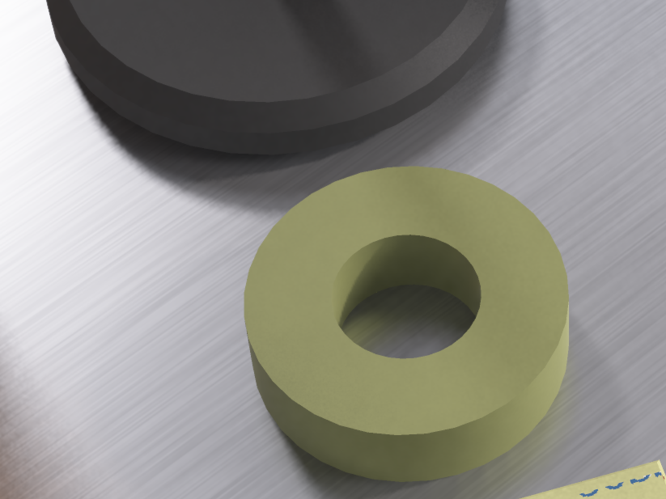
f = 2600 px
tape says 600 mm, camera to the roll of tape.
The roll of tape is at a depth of 600 mm.
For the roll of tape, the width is 76 mm.
